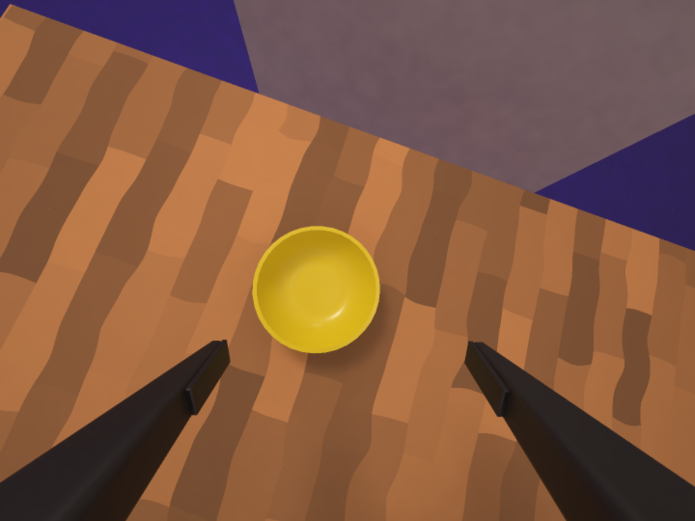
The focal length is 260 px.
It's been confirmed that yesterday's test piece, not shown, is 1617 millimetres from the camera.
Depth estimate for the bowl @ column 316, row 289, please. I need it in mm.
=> It's about 216 millimetres away.
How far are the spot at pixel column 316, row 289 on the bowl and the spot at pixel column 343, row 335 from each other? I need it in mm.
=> Close to 44 millimetres.
